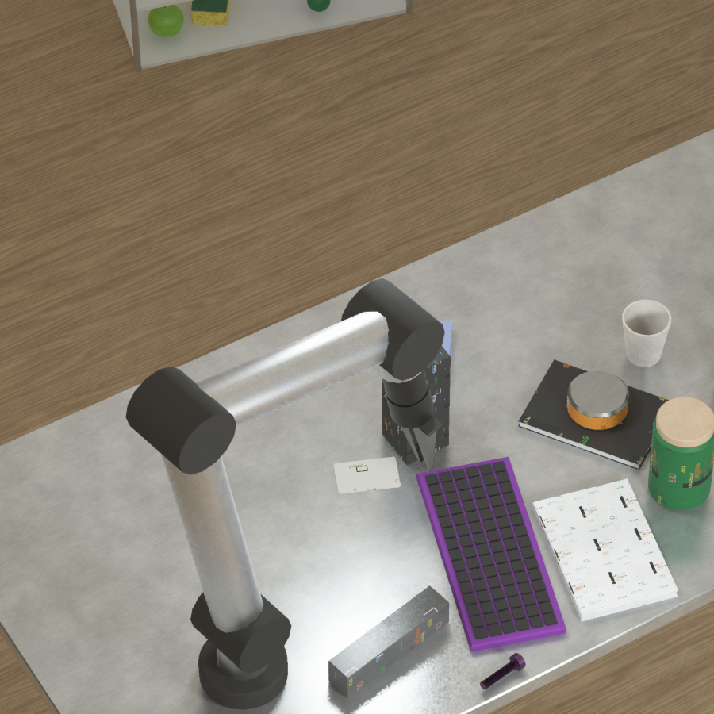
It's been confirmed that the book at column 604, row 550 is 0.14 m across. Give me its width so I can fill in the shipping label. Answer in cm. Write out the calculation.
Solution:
Physical span ≈ 14.0 cm (from the question)
So the width is 14.0 cm.
